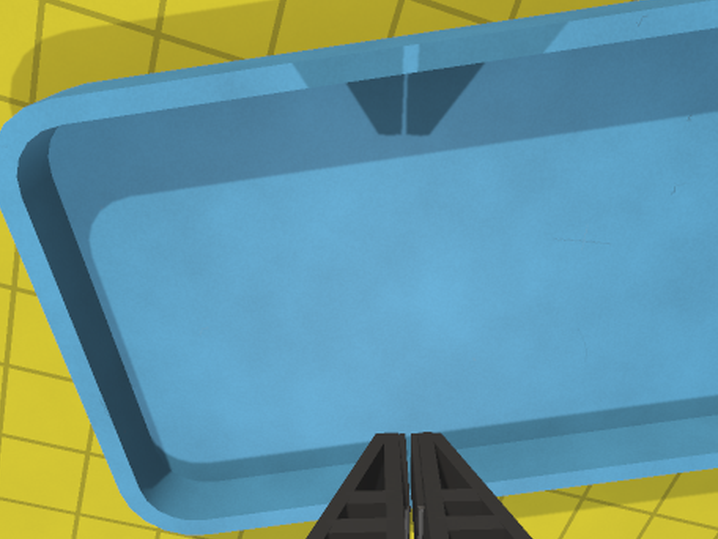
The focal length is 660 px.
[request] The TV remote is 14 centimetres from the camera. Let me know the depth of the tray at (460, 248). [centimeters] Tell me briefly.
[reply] I'd estimate 19.4 cm.
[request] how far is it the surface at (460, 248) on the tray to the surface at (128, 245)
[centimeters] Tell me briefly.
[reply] Around 9.7 cm.
